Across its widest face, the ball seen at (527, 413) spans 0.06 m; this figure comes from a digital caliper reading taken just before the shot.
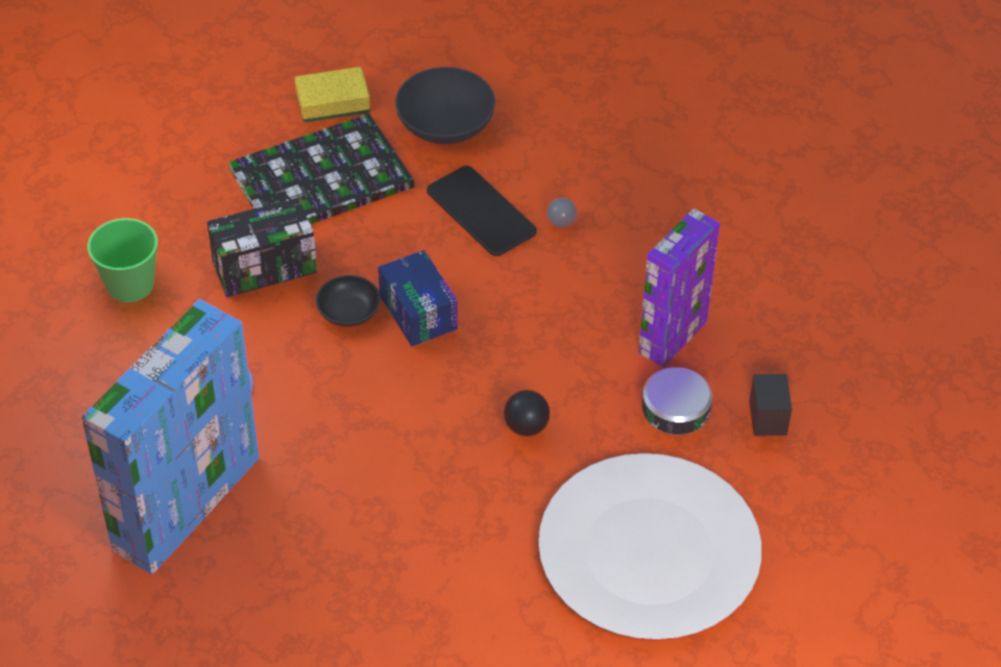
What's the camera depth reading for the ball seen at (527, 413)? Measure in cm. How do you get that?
Physical span = 6.0 cm, as given
Endpoints: (510, 397), (542, 428)
Span in the image = √((542 - 510)² + (428 - 397)²) = 45 px
Focal length ≈ 2150 px
Distance = focal length × physical span / span in the image = 2150 × 6.0 / 45 = 286.7 cm
